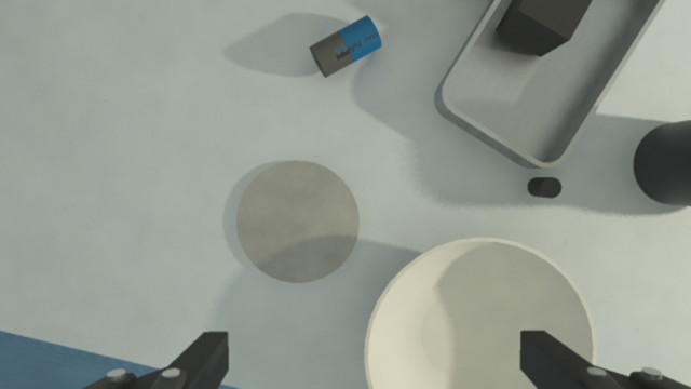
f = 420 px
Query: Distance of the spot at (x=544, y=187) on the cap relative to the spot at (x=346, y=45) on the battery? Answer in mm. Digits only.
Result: 185
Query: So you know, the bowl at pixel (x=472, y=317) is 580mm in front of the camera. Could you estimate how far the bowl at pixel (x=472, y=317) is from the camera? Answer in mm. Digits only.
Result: 580
